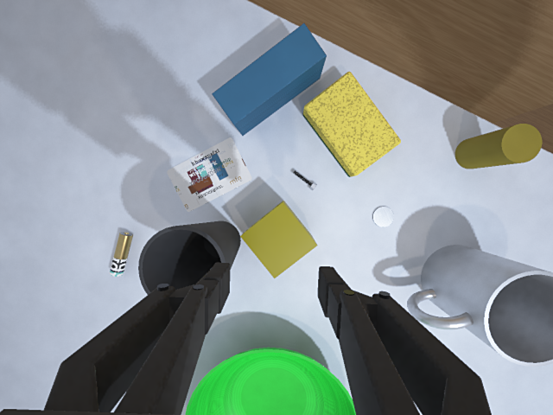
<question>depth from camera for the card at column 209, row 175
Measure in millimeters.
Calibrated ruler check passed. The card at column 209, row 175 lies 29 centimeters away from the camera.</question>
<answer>290 millimetres.</answer>
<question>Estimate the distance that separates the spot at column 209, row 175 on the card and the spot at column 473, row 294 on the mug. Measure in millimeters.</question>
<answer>278 millimetres.</answer>
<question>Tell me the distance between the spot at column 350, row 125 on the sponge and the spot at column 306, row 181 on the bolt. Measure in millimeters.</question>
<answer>73 millimetres.</answer>
